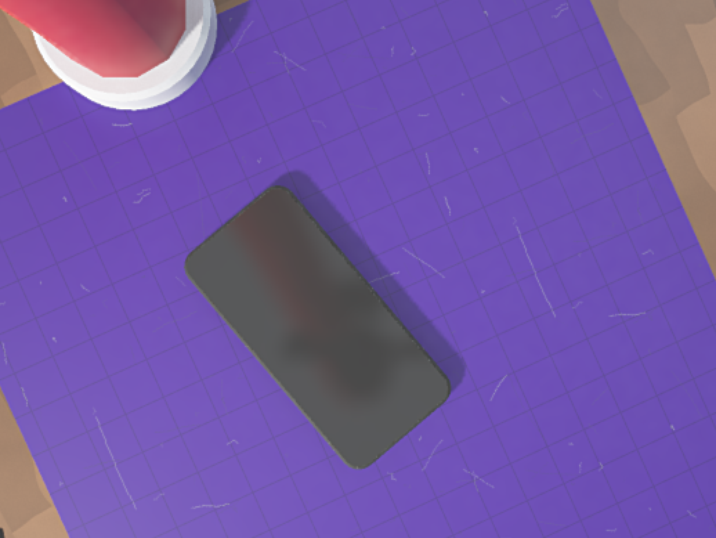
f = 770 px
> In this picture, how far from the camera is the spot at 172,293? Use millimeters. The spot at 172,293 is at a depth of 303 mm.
303 mm
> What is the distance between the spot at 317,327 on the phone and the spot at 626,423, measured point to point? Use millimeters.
128 mm
